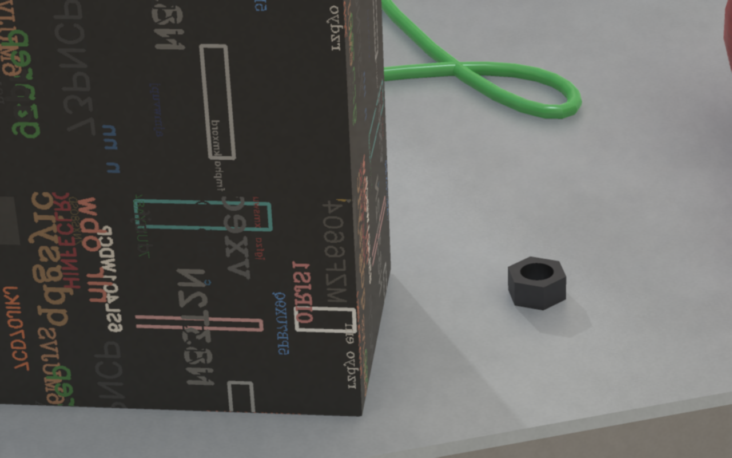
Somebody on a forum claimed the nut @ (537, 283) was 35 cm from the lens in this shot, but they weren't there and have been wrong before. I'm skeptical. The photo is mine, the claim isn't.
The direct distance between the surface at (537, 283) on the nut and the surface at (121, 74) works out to 12.5 cm.
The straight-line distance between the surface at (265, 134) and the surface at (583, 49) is 21.7 cm.
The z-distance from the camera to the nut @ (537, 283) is 50.8 cm.
